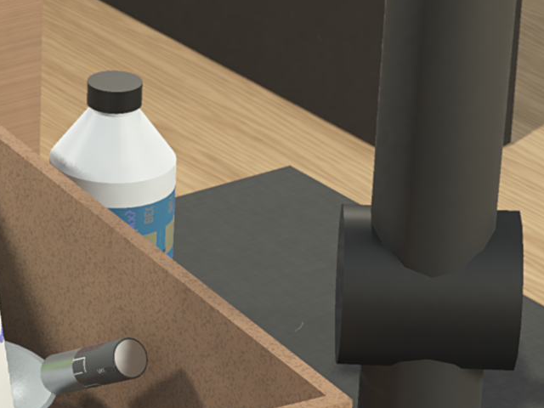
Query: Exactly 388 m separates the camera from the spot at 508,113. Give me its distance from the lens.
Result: I think there's been a mix-up: it looks like 388 centimetres, not 388 m.
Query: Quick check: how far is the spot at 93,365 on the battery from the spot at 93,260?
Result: Around 8 centimetres.
